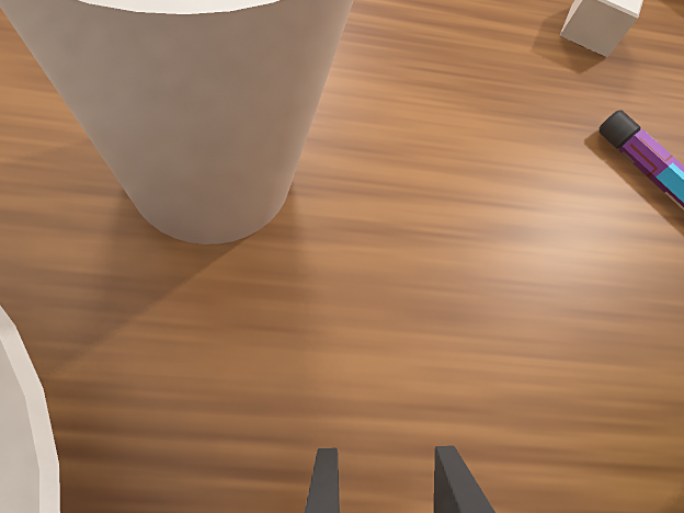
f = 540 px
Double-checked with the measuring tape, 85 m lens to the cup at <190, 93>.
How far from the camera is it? Roughly 85 millimeters. The 85 m figure must have the wrong number or unit.
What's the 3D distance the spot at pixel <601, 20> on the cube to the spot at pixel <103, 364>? 202 millimeters
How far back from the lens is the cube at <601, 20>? 197 millimeters
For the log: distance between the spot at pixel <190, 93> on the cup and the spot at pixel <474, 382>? 104 millimeters
